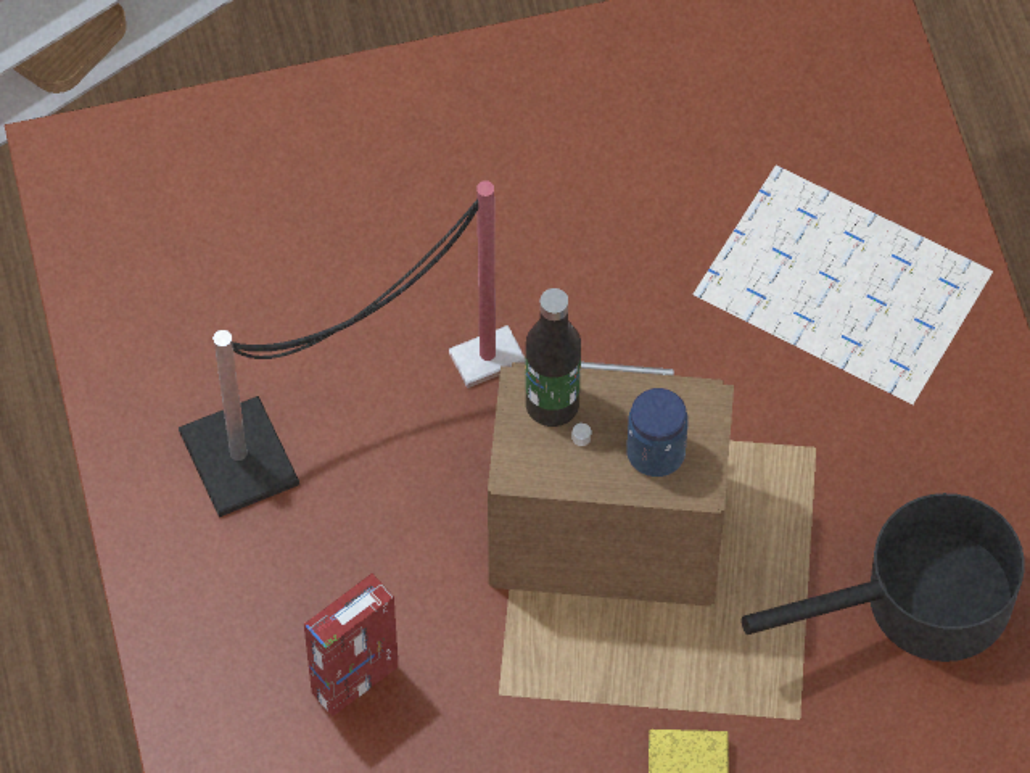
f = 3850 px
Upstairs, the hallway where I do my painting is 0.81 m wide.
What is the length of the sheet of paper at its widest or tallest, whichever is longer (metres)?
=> The span of the sheet of paper along its longest direction is 0.3 m.
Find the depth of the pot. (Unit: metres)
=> The pot is at a depth of 4.43 m.
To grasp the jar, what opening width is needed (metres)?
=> The width of the jar is 0.06 m.
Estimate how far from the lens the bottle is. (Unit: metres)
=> The range from the camera to the bottle is 4.13 m.
